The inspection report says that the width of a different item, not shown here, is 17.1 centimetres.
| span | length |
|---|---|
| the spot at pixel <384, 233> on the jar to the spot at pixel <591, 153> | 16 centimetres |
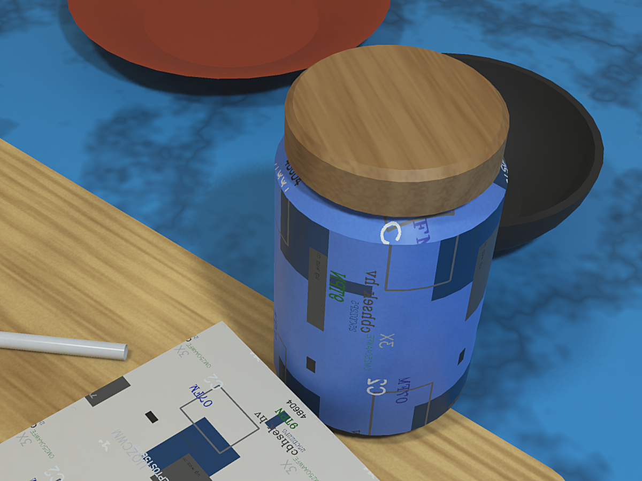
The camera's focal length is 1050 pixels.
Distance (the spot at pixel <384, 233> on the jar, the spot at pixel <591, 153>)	16 centimetres.
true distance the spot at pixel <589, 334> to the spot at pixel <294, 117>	16.3 centimetres.
